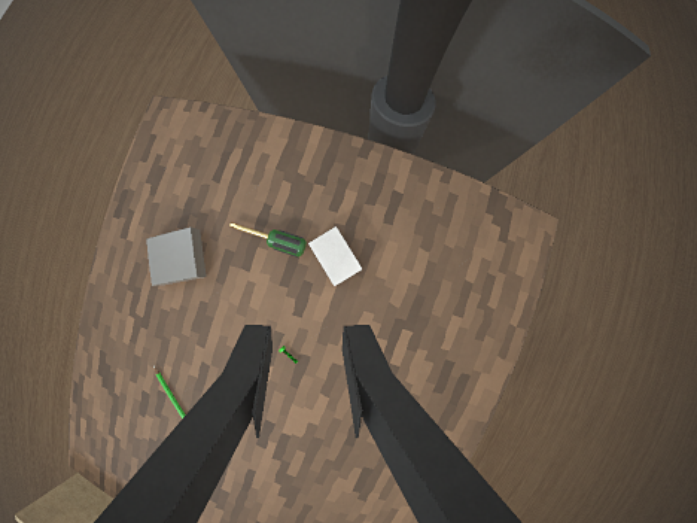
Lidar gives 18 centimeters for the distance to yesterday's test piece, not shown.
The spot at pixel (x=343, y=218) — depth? 43 centimeters
